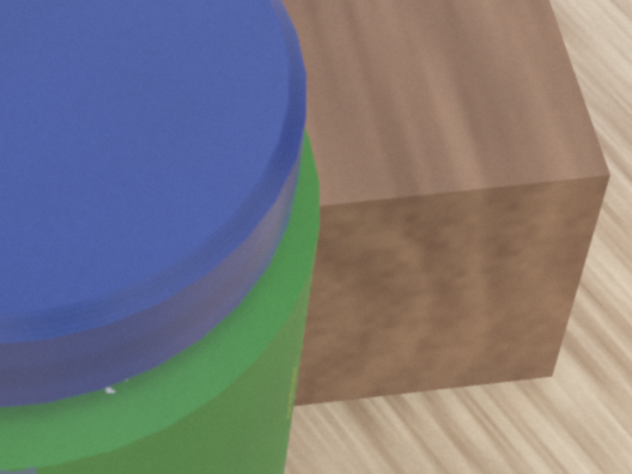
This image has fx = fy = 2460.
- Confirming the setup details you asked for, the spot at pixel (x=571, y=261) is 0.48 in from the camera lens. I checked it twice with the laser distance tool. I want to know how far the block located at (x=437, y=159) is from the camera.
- 14.7 in
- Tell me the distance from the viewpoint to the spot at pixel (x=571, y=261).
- That 0.48 in doesn't fit this picture. I'd estimate 15.3 in.
